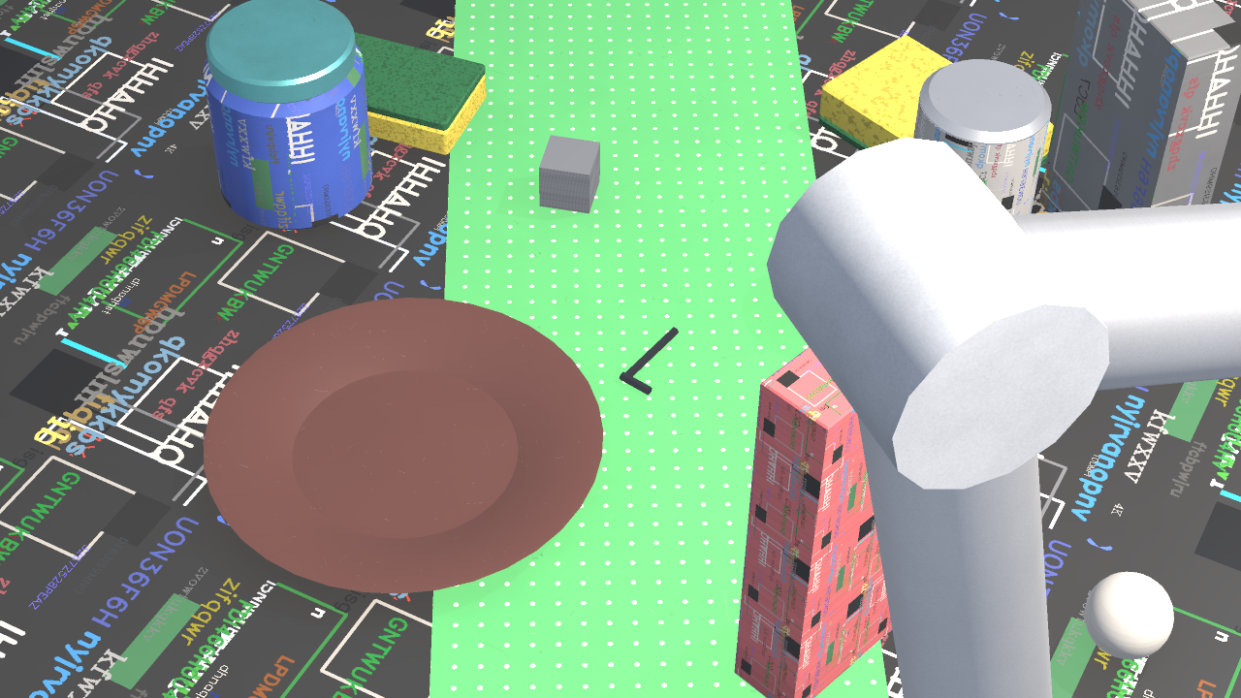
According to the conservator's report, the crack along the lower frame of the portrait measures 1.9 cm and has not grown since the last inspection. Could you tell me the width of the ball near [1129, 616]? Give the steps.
Depth: about 99.3 cm
Endpoints: (1085, 615), (1173, 615)
Size in pixels = 1173 - 1085 = 88 px
Focal length: about 2200 px
True size = depth * size in pixels / focal length = 99.3 * 88 / 2200 = 4.0 cm
